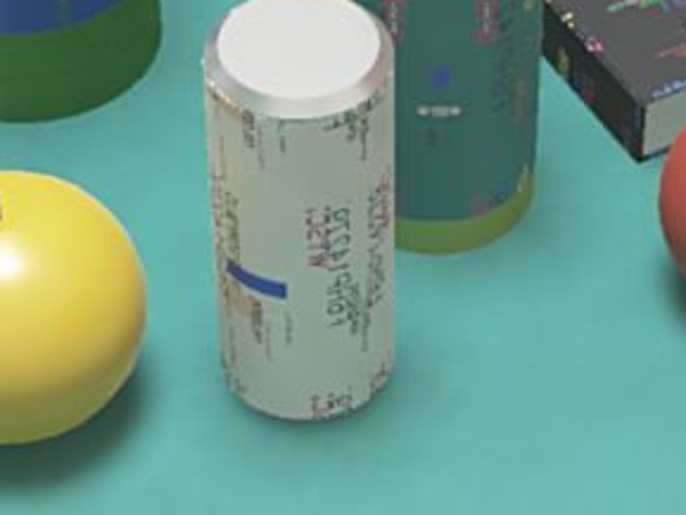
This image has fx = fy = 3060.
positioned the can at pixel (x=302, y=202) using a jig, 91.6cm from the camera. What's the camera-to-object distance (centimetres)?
The camera is 91.6 centimeters from the can at pixel (x=302, y=202).
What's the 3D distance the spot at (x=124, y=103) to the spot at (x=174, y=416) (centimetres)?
14.9 centimeters
